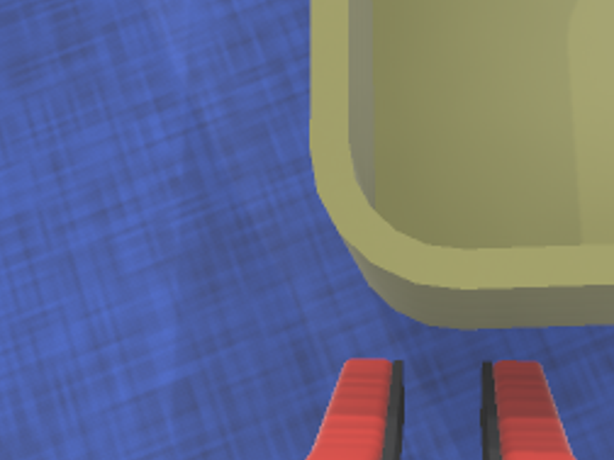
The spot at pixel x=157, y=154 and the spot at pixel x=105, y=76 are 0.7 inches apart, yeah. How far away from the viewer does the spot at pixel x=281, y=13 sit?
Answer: The spot at pixel x=281, y=13 sits 6.1 inches from the camera.
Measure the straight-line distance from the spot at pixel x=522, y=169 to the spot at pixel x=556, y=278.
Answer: Taking depth into account, the spot at pixel x=522, y=169 and the spot at pixel x=556, y=278 are 1.7 inches apart.
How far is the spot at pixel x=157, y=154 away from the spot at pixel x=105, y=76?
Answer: From the spot at pixel x=157, y=154 to the spot at pixel x=105, y=76 it is 0.7 inches.
